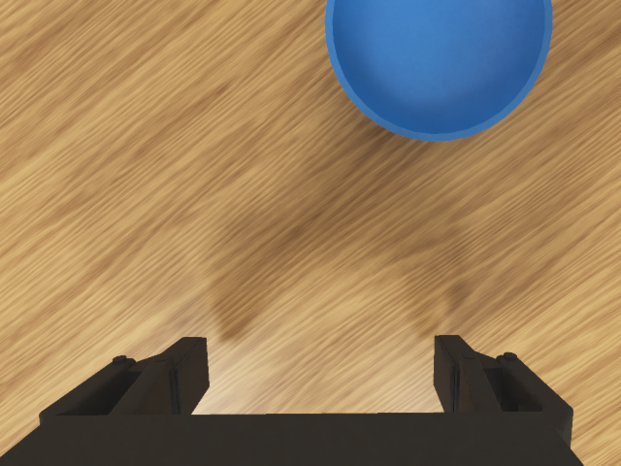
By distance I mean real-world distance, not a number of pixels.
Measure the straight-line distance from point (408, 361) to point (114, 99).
roughly 18.3 cm
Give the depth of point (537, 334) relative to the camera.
roughly 17.5 cm
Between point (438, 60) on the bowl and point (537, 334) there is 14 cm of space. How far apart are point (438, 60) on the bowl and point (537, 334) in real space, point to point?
14 cm
